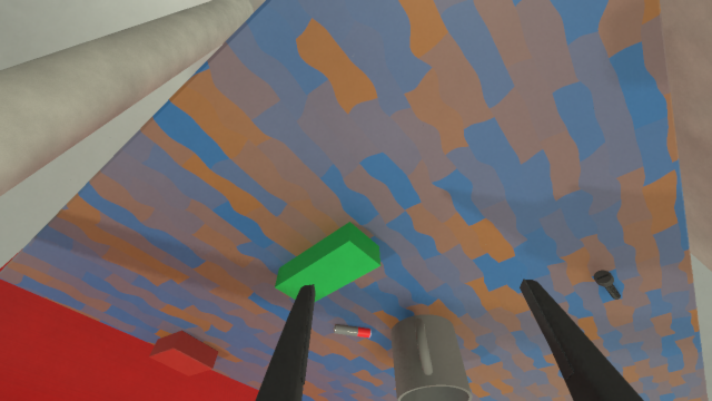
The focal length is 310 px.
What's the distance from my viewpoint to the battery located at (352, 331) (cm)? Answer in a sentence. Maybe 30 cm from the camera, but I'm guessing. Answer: Relative to the camera, the battery located at (352, 331) sits at a depth of 36.8 cm.
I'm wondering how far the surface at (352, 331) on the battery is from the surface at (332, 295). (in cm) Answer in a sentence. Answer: The segment joining the surface at (352, 331) on the battery and the surface at (332, 295) has a length of 6.3 cm.
